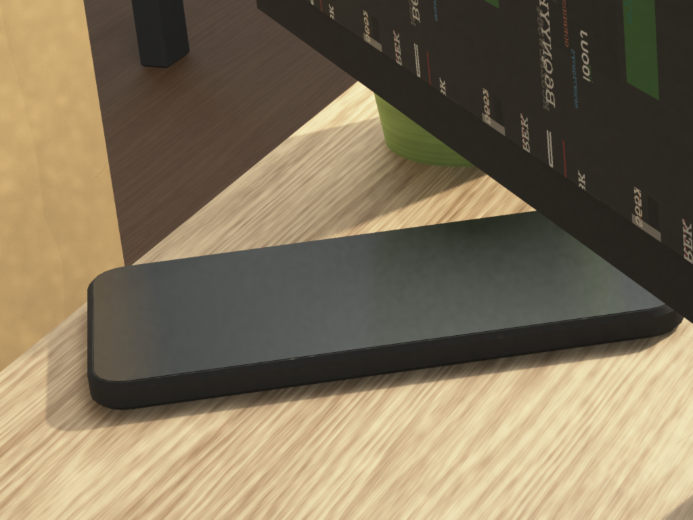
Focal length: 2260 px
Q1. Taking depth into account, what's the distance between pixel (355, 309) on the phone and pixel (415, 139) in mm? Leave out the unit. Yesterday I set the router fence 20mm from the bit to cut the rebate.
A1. 121

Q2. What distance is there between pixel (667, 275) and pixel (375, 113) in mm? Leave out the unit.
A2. 418

